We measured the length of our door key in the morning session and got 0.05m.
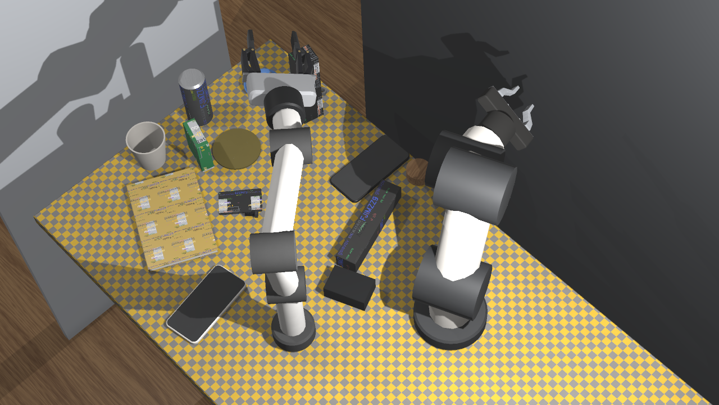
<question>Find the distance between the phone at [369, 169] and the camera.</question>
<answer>2.48m</answer>
